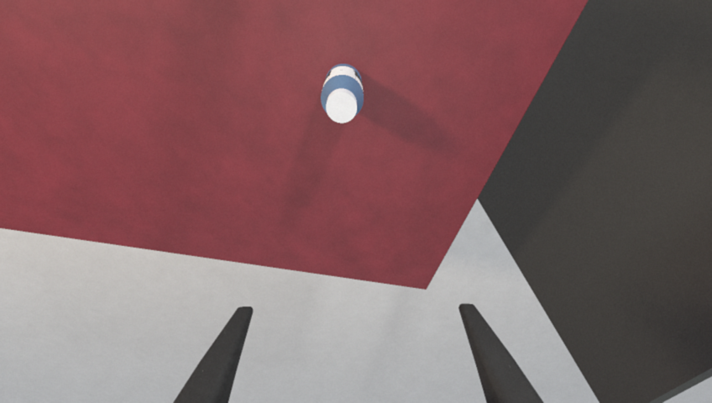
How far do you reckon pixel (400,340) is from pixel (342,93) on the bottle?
approximately 222.7 centimeters
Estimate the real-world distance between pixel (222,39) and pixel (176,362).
approximately 274.4 centimeters
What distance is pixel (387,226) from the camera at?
approximately 50.1 centimeters
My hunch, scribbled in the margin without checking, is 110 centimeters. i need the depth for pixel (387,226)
approximately 50.1 centimeters
